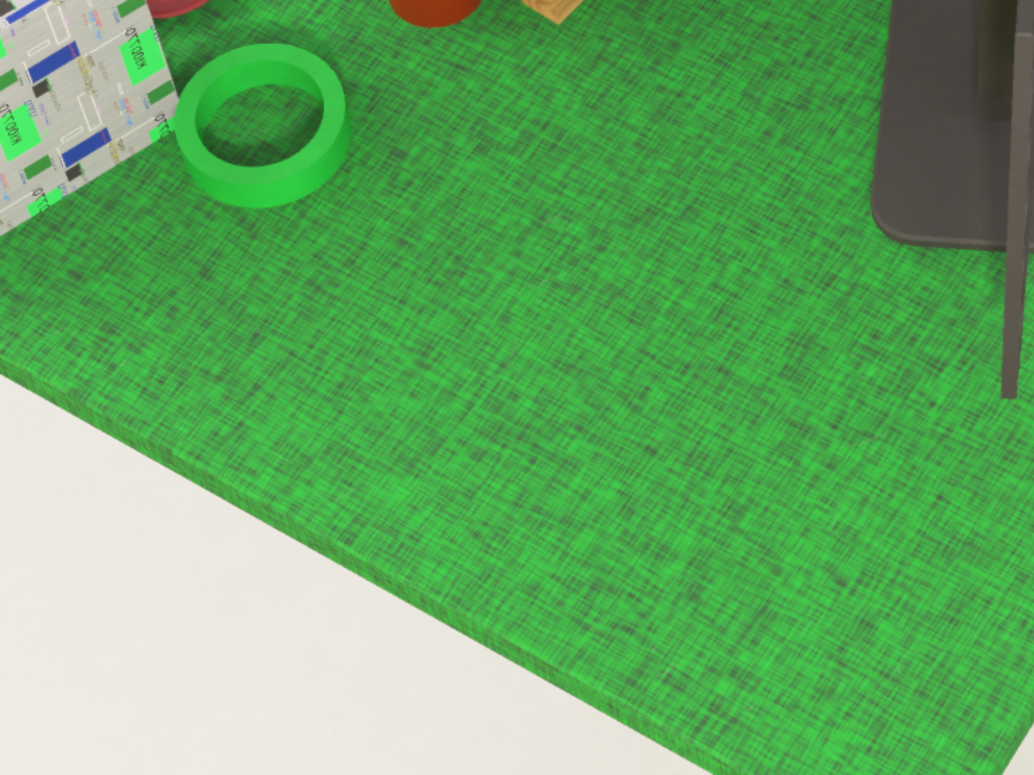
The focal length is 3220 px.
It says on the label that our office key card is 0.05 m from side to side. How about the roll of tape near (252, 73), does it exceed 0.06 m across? yes
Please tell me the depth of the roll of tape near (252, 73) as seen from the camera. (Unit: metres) about 1.9 m
